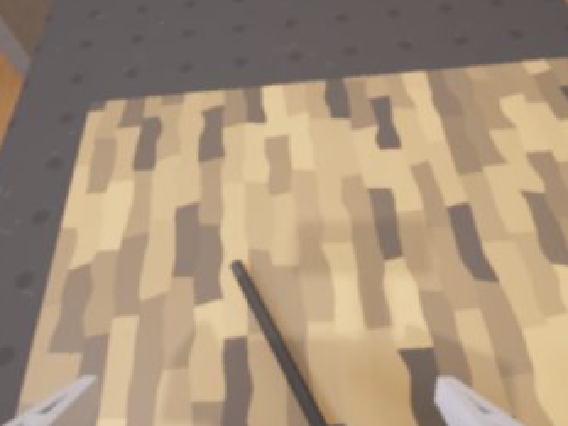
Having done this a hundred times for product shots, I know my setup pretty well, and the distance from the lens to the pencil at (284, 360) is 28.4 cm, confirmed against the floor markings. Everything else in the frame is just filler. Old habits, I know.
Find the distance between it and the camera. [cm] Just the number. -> 28.4
